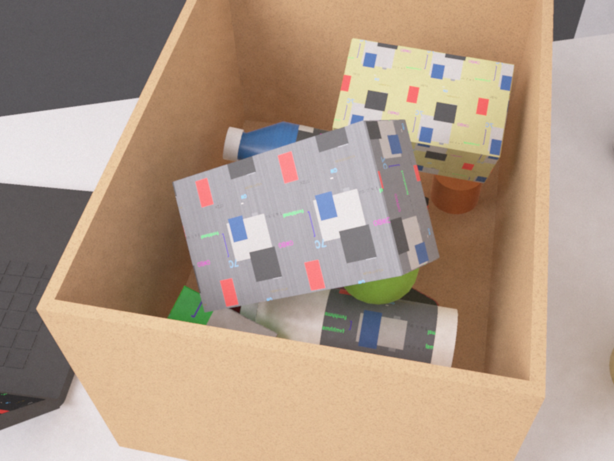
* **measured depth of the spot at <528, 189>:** 53.9 cm.
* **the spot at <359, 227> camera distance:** 47 cm.
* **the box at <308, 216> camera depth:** 48.8 cm.
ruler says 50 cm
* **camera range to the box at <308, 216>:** 50 cm.
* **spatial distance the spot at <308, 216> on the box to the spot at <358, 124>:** 7.1 cm.
